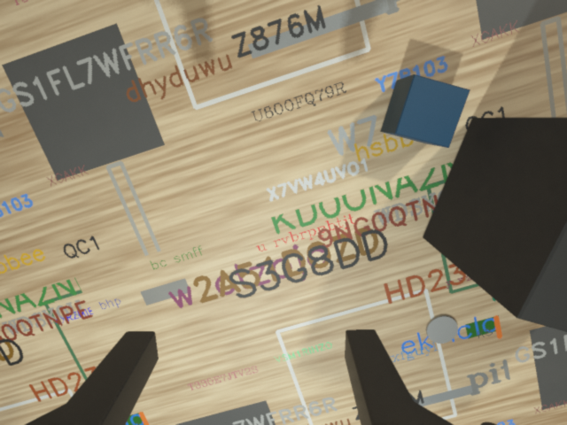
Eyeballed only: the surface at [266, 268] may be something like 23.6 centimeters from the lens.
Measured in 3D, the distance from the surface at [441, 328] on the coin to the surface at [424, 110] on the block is 15.3 centimeters.
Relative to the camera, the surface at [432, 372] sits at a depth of 26.1 centimeters.
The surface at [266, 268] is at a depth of 24 centimeters.
